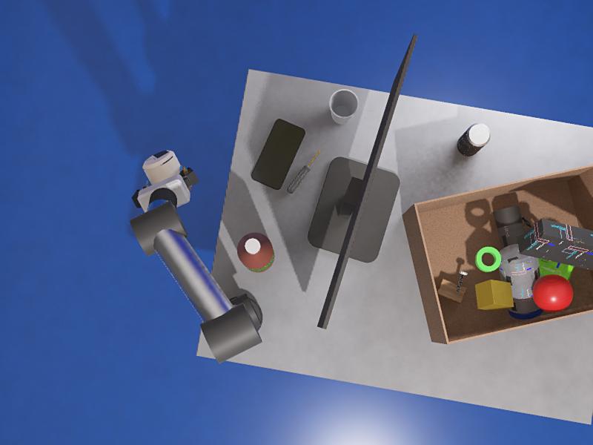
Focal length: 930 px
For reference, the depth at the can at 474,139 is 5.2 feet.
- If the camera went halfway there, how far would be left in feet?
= 2.6
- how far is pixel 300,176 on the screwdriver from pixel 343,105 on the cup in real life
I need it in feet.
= 0.5
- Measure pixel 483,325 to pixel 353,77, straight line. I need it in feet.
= 2.7
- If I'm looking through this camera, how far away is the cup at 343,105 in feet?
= 5.5
